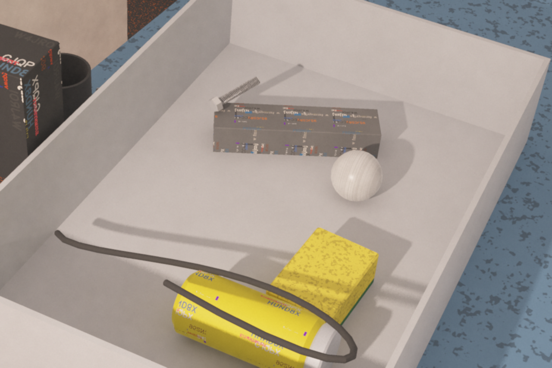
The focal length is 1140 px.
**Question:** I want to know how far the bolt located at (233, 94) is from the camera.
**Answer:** About 1287 mm

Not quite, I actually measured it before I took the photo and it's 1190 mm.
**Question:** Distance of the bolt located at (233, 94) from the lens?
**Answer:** 1190 mm

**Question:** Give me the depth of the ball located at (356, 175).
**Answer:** About 1117 mm

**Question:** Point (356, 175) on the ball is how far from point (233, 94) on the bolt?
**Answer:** About 168 mm

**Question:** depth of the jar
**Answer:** About 948 mm

